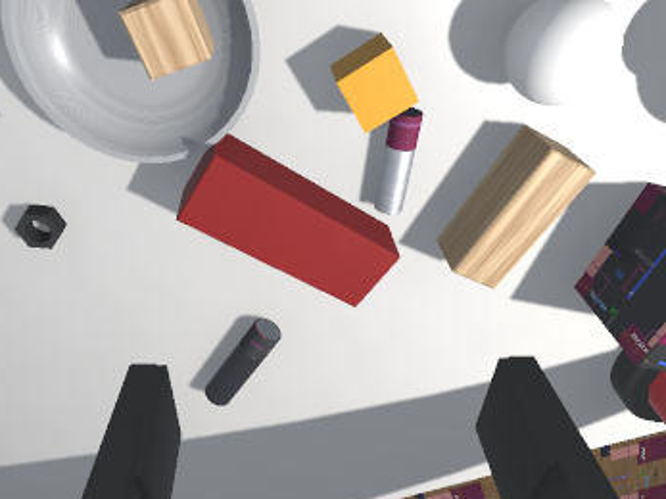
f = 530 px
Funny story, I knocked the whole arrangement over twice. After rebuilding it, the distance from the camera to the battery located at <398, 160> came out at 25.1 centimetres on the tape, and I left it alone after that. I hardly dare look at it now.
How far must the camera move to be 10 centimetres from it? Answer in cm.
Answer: 15.1 centimetres
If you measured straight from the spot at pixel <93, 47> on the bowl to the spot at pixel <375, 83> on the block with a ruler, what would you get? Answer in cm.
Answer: 11.7 centimetres
